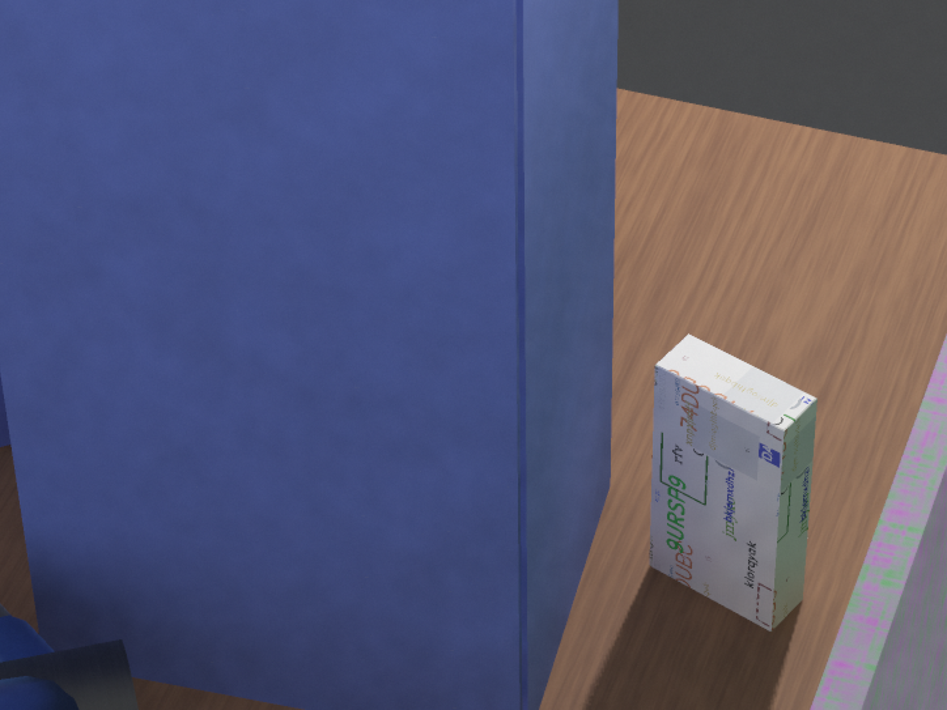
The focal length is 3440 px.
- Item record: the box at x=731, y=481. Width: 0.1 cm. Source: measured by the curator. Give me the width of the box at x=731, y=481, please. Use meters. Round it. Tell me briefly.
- 0.1 cm can't be right. It looks like about 0.1 meters.
